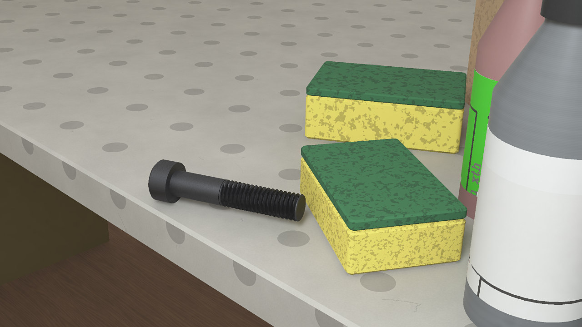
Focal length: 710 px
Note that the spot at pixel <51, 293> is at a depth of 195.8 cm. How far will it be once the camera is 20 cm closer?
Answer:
175.8 cm
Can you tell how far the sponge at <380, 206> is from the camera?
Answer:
35.9 cm
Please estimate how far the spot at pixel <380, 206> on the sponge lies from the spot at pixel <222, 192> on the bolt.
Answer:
9.7 cm
